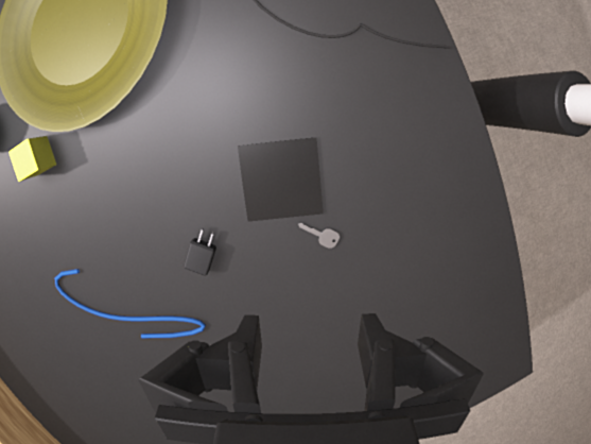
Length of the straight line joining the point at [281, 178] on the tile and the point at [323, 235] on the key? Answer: Approximately 8 centimeters.
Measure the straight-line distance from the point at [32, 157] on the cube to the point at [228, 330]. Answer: approx 33 centimeters
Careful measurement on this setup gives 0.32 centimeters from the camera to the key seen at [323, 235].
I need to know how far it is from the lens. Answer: That 0.32 centimeters doesn't fit this picture. I'd estimate 40 centimeters.
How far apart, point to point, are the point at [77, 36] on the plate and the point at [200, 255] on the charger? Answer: My estimate is 31 centimeters.
